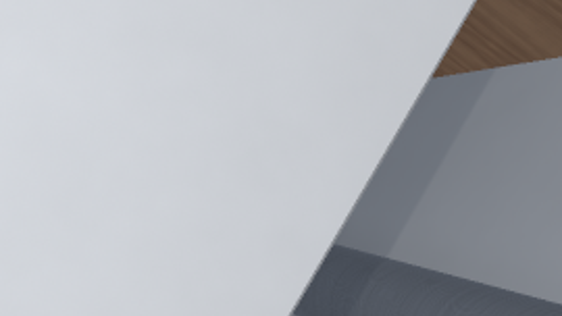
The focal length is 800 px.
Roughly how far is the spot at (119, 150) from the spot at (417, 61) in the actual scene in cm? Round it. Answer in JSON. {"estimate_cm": 12}
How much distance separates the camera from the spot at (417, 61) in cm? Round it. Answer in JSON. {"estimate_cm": 33}
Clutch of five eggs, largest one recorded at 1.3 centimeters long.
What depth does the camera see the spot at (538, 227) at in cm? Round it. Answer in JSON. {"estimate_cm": 66}
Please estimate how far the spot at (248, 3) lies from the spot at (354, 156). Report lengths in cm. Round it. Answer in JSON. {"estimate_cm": 7}
